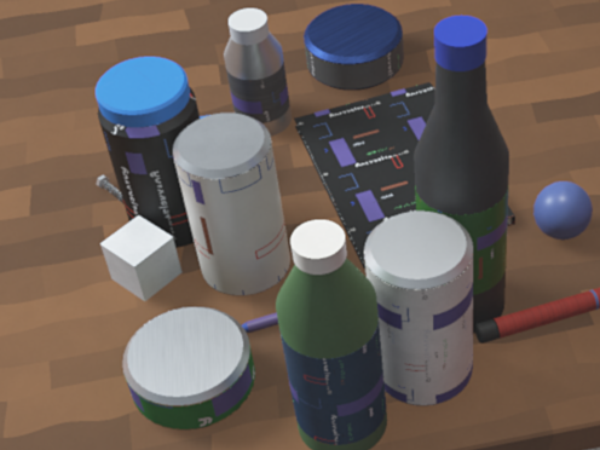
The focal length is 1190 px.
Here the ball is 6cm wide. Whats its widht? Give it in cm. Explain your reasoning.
Actual span = 6.0 cm (from the question)
There's nothing to calculate: the width is 6.0 cm.
